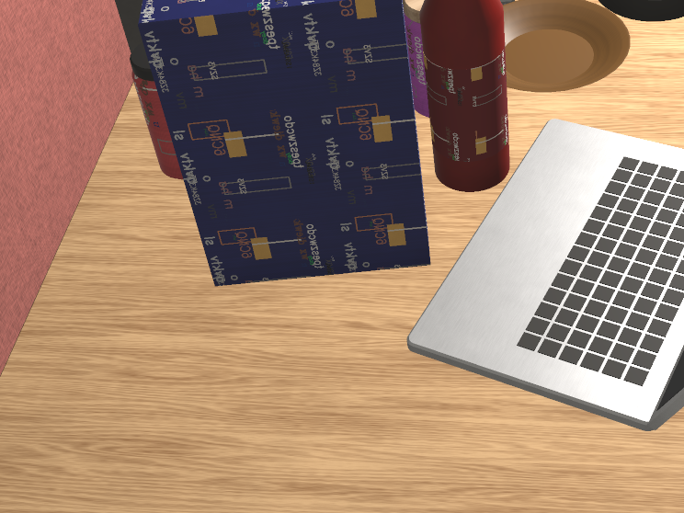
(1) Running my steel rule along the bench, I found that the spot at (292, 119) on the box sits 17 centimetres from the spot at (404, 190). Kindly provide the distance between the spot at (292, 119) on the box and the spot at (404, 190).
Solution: 17 centimetres
